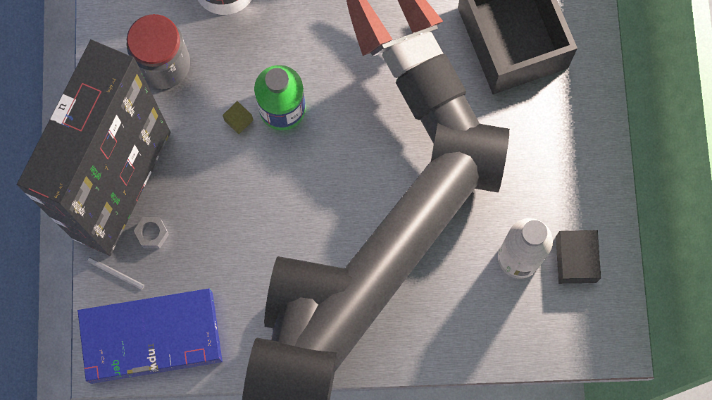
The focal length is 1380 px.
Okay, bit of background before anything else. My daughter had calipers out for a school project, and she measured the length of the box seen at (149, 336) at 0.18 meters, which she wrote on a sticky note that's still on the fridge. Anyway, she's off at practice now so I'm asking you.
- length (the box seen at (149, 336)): 0.18 meters.
